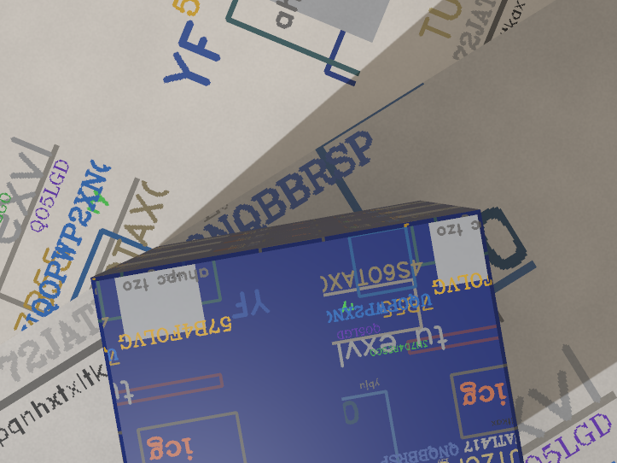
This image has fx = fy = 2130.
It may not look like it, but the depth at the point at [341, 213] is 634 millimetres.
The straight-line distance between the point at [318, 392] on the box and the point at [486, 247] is 44 millimetres.
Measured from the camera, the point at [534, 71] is 633 millimetres away.
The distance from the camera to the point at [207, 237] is 629 millimetres.
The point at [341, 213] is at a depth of 634 millimetres.
